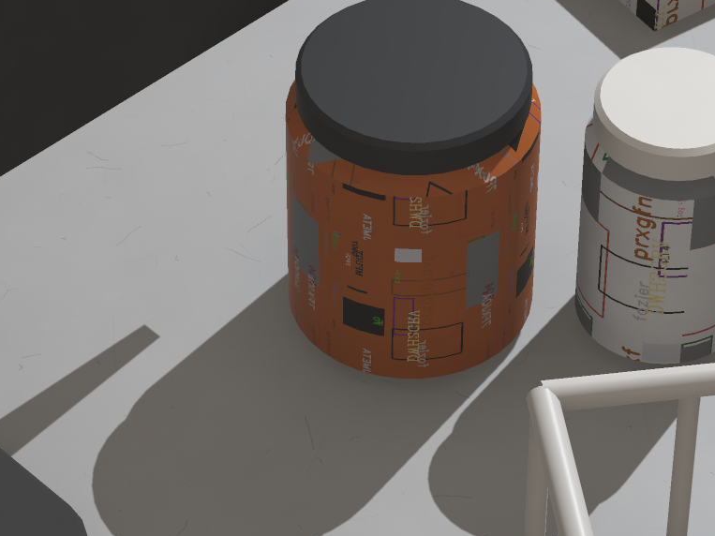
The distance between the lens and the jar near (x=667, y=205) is 1.25m.
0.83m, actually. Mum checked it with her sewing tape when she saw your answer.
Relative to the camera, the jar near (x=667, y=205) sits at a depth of 0.83m.
